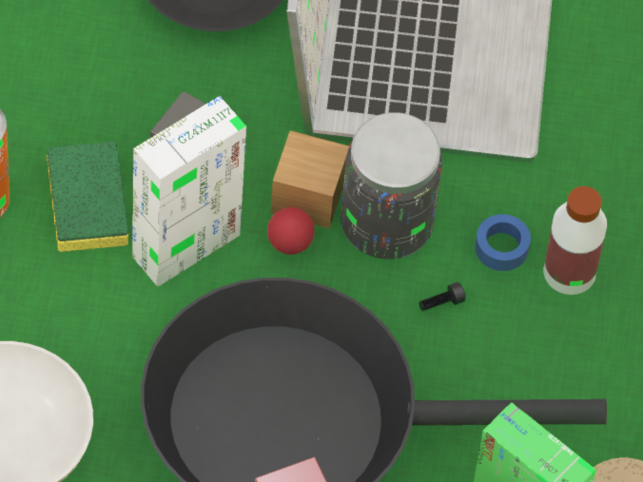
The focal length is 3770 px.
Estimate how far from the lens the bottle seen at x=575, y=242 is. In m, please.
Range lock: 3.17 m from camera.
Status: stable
3.17 m
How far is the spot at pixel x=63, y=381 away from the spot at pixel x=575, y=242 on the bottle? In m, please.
0.45 m
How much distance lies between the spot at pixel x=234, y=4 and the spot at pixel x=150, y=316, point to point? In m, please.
0.33 m
